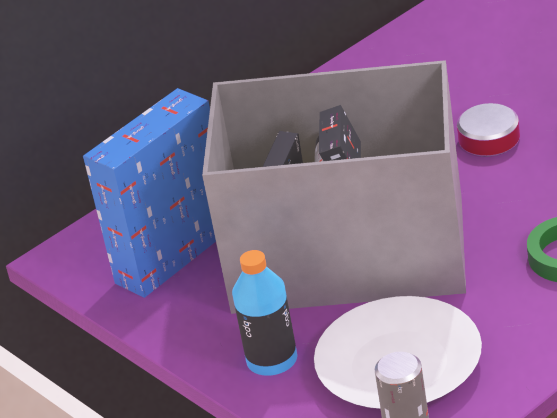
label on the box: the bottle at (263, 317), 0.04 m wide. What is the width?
Edge to edge, the bottle at (263, 317) spans 0.04 m.
